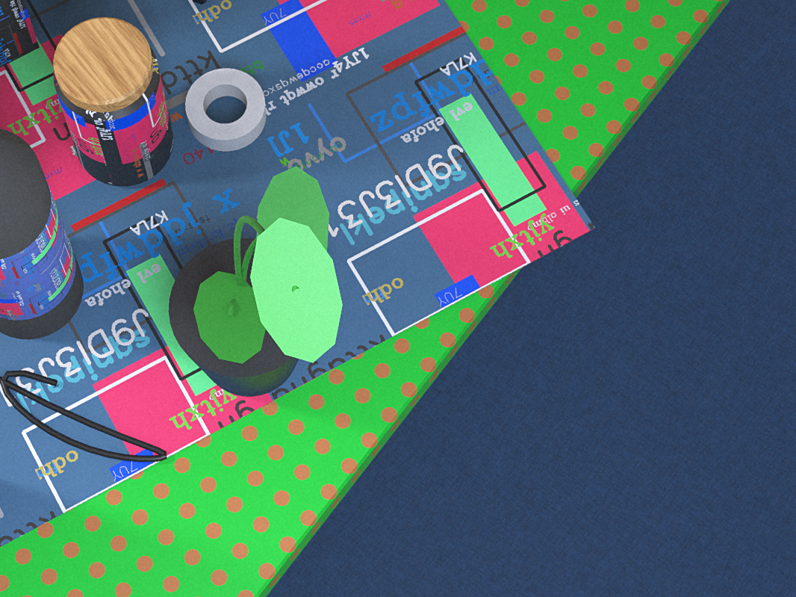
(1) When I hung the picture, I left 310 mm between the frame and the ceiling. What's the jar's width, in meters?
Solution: ~0.07 meters
